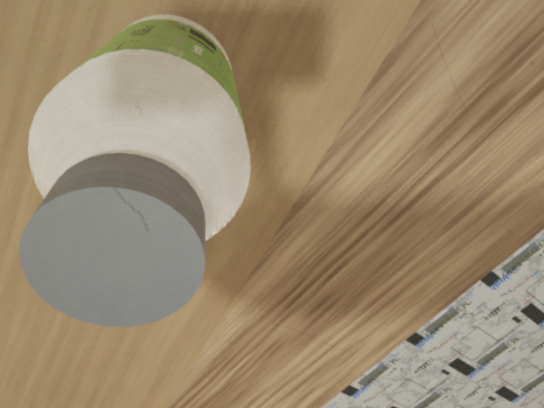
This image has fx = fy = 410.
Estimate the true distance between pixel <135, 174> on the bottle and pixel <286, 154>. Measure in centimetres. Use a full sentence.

Between pixel <135, 174> on the bottle and pixel <286, 154>, the distance is 13.5cm.

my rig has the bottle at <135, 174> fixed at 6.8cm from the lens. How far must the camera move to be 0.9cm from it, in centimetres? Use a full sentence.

It works out to 5.9cm.

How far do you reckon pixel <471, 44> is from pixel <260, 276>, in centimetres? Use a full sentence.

In the real scene, pixel <471, 44> and pixel <260, 276> are separated by 15.6cm, point to point.

